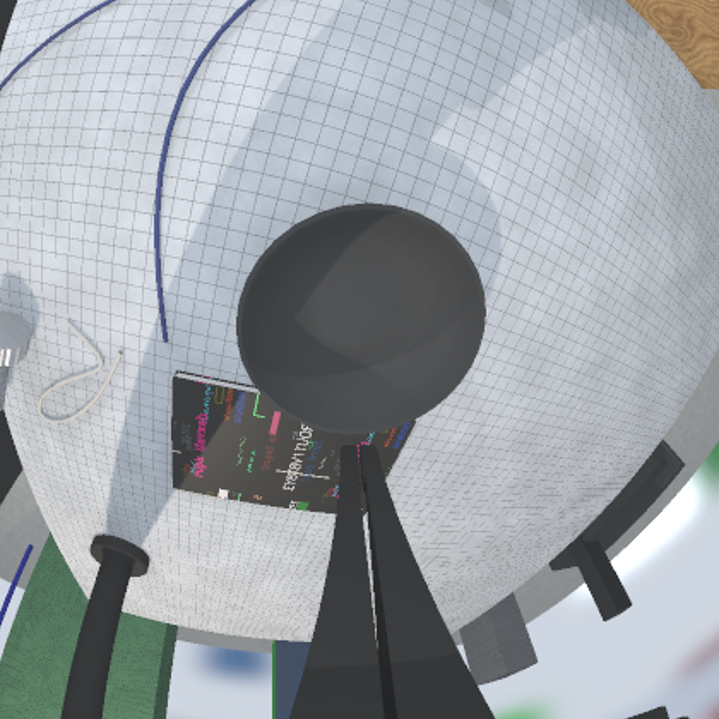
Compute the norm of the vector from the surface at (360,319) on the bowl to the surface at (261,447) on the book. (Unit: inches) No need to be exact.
5
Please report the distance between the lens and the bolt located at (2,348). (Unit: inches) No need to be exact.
7
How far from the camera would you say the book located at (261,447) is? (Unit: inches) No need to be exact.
12
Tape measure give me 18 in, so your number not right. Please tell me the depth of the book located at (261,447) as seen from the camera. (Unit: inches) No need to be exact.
18
